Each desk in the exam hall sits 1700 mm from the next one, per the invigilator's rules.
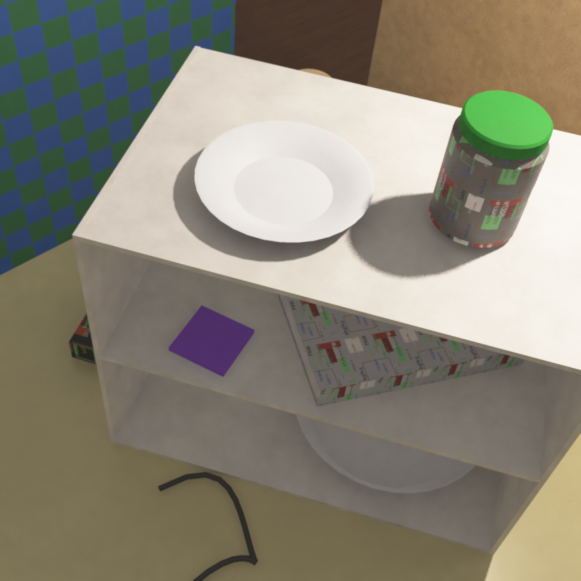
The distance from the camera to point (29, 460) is 907 mm.
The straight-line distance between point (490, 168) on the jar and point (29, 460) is 613 mm.
